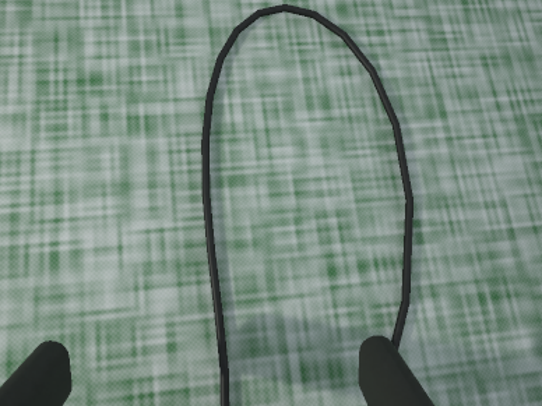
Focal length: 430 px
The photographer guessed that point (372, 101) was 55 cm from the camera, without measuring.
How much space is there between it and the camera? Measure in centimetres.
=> Around 20.9 cm
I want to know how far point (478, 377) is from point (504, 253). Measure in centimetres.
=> Around 5.6 cm
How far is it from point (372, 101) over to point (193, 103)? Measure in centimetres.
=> Around 8.5 cm
